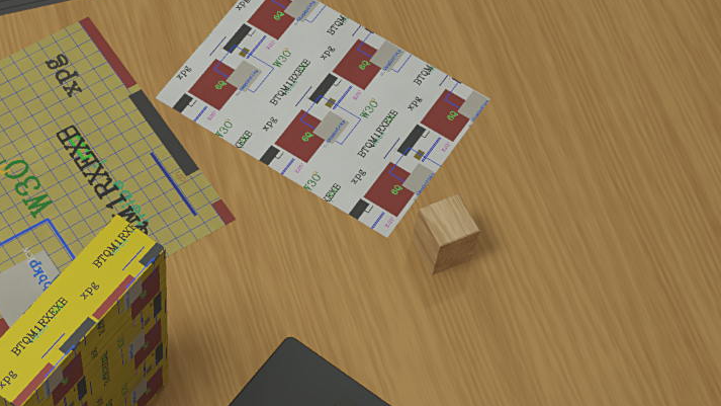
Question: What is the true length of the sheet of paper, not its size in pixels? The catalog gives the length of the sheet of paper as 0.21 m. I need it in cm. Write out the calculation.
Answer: Real size = 21.0 cm (as stated)
So the length is 21.0 cm.
